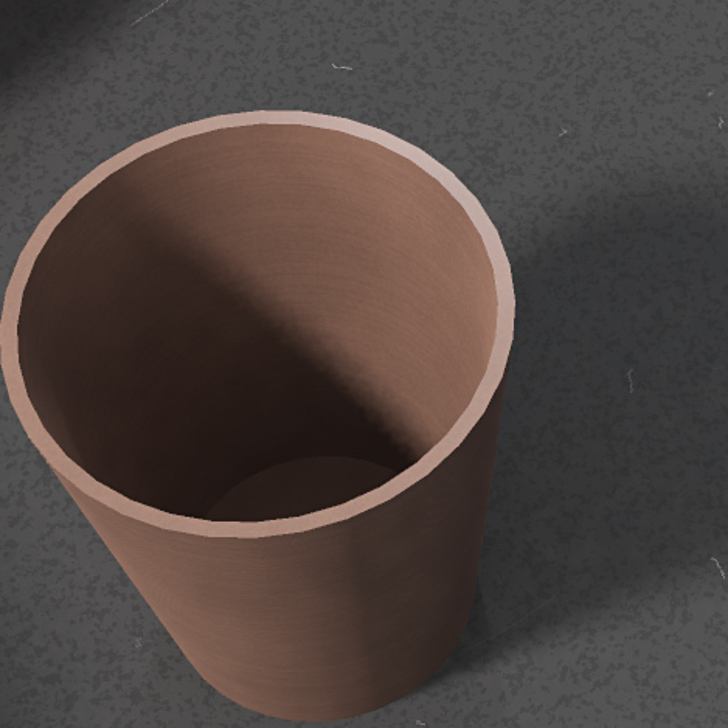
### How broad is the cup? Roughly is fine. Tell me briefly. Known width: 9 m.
I think there's been a mix-up: it looks like 9 centimetres, not 9 m.

